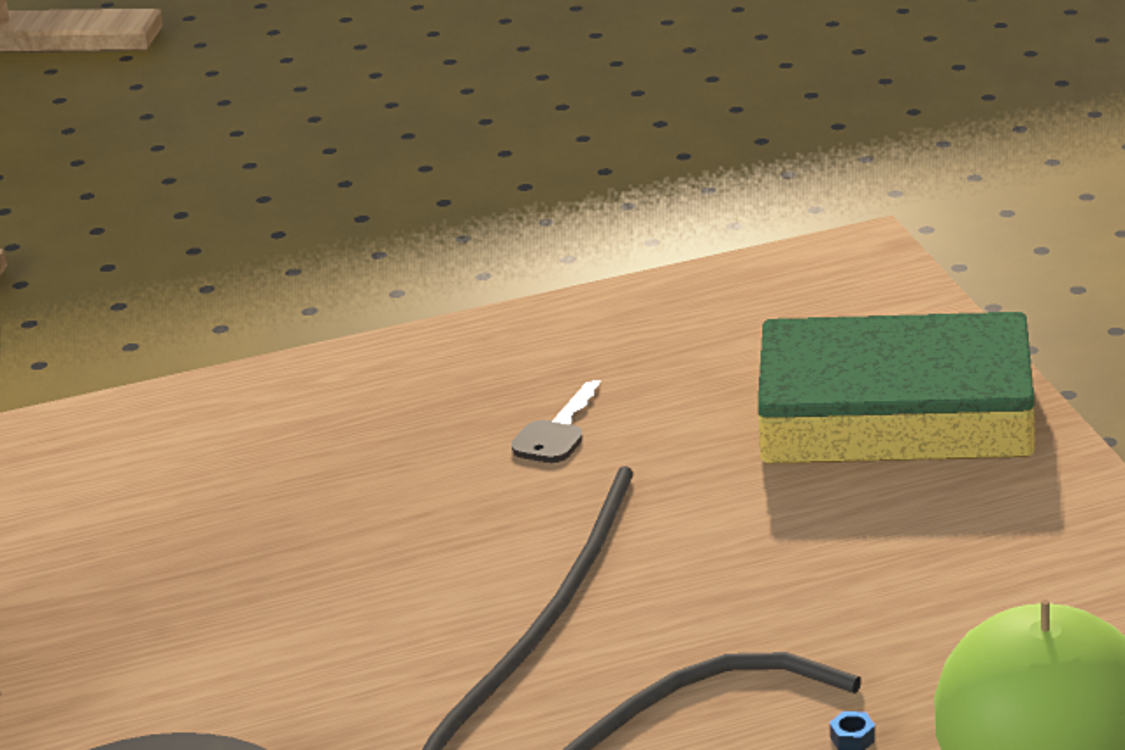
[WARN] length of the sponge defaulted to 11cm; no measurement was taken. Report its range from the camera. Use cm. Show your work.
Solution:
True size: about 10.1 cm
Endpoints: (759, 391), (1032, 384)
Size in pixels = sqrt((1032 - 759)^2 + (391 - 384)^2) = 273 px
Focal length: about 2820 px
Distance = focal length * true size / size in pixels = 2820 * 10.1 / 273 = 104.3 cm
